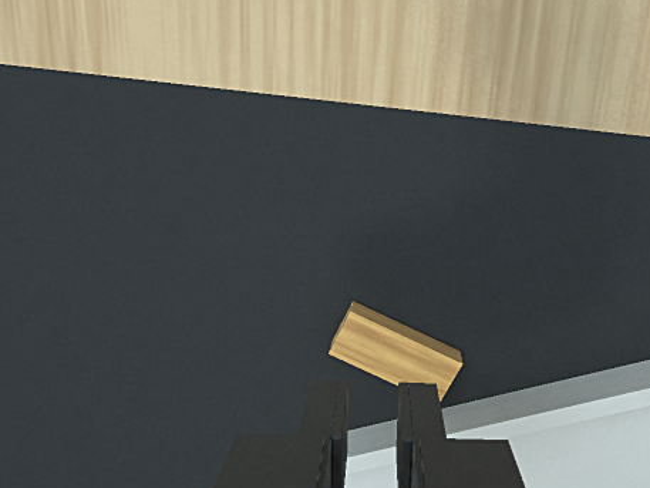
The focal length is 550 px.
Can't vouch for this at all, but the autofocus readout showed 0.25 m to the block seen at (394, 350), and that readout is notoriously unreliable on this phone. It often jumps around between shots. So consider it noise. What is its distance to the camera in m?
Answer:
Around 0.221 m.
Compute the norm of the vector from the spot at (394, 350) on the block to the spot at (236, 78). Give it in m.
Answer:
Around 0.122 m.
